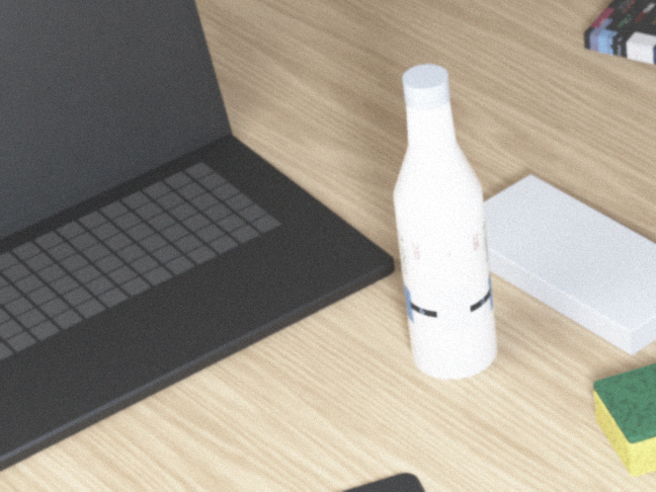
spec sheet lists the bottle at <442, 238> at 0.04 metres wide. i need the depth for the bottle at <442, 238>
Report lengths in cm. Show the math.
Physical size = 4.0 cm (from the question)
Opposite edges: (397, 226), (484, 216)
Size in pixels = √((484 − 397)² + (226 − 216)²) = 88 px
Focal length ≈ 2810 px
Distance from the camera = focal length × physical size ÷ size in pixels = 2810 × 4.0 ÷ 88 = 127.7 cm
